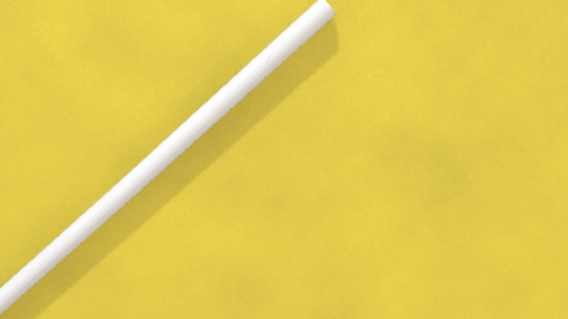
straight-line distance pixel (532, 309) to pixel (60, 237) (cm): 14.9
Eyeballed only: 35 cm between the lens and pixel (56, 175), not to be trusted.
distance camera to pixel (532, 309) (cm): 21.4
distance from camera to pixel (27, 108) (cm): 19.9
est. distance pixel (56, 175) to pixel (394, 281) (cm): 11
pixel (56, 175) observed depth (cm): 20.3
